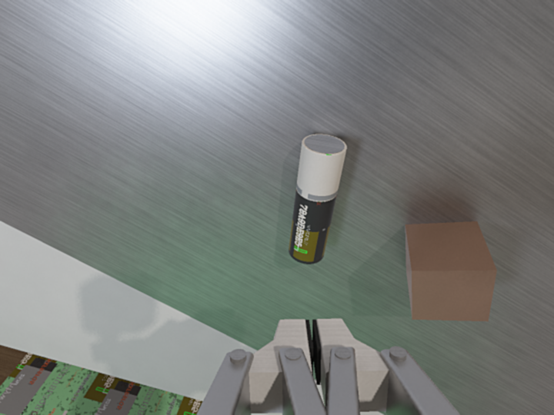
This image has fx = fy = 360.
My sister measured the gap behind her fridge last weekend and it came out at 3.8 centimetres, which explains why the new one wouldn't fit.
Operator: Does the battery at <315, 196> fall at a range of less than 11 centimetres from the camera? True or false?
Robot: False.
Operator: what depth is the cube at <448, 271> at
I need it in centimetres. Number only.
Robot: 16.5
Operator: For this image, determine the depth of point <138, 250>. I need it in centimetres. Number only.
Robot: 25.5
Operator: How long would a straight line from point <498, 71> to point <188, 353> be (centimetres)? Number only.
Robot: 31.2
